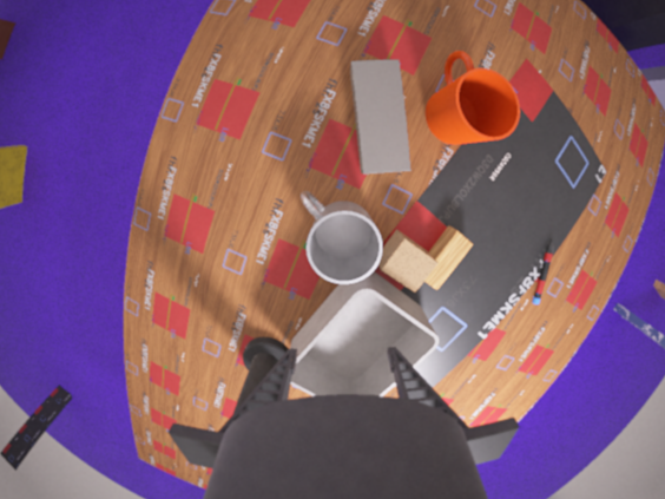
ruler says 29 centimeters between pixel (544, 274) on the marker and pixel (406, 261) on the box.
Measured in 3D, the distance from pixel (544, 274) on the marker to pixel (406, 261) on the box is 29 centimeters.
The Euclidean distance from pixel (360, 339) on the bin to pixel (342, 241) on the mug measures 17.5 centimeters.
